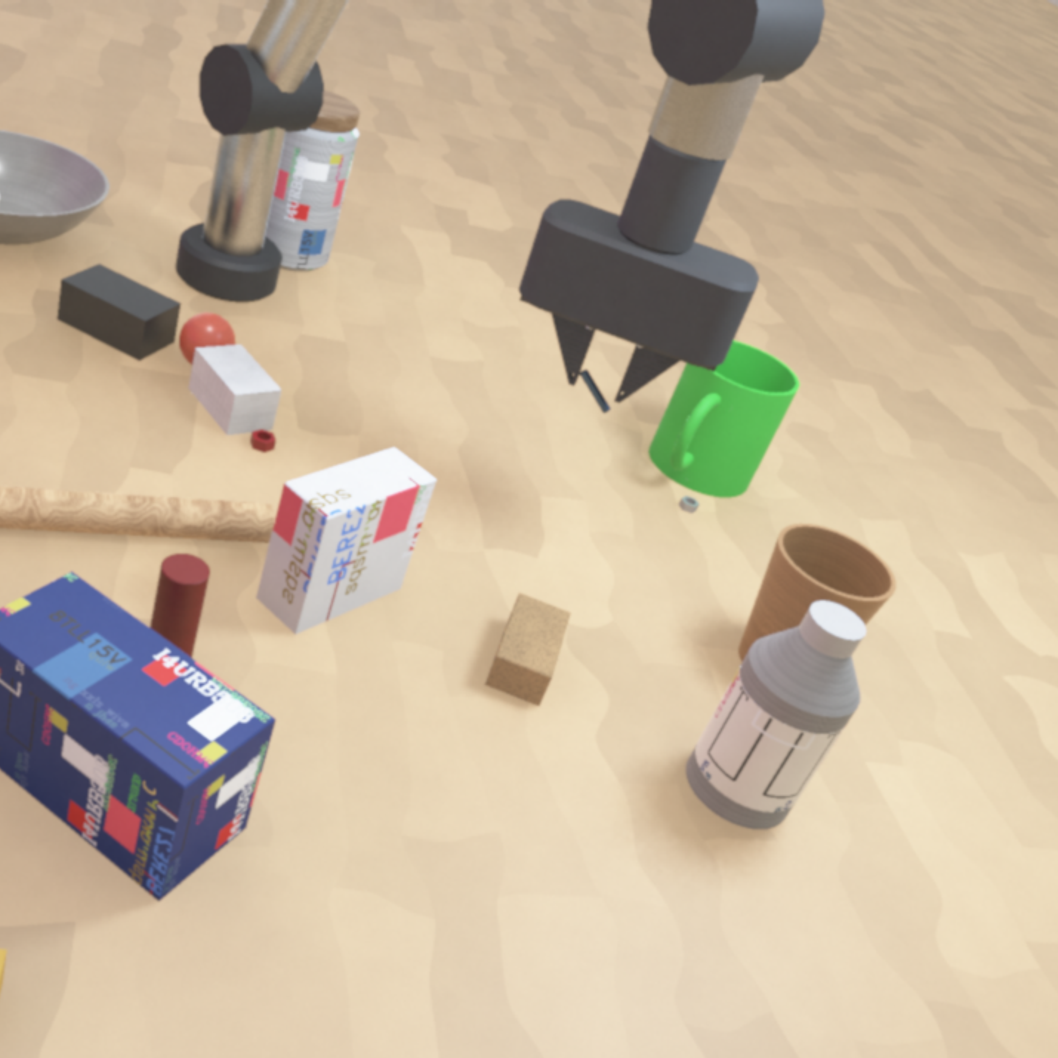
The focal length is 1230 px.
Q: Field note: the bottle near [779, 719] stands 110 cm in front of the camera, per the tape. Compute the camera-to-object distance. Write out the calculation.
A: Depth = 110.0 cm (from the question)
Answer: 110.0 cm
